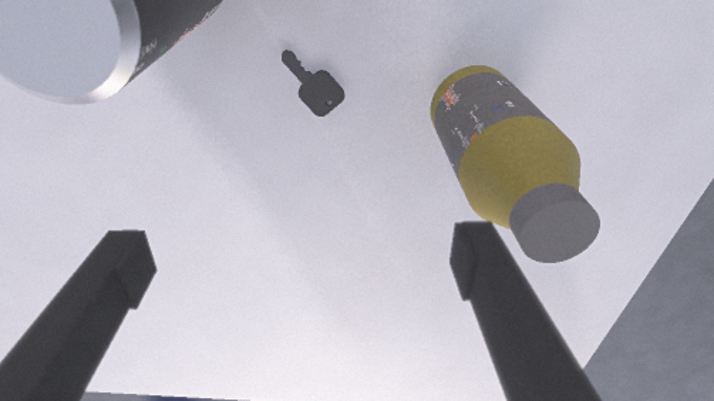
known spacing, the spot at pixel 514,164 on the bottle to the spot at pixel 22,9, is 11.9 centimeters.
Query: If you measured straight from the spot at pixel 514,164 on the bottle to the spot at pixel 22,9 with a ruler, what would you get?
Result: 11.9 centimeters
